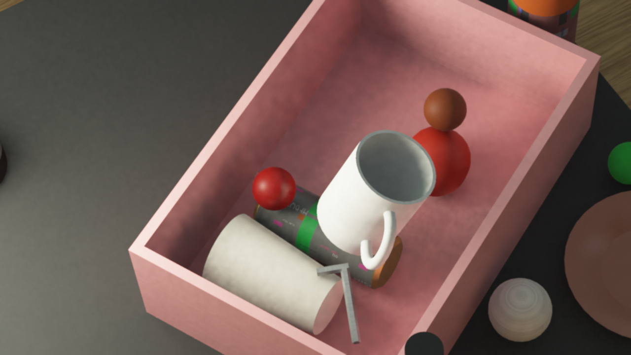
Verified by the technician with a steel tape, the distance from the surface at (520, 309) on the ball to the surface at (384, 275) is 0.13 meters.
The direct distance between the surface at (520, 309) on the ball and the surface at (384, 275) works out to 0.13 meters.
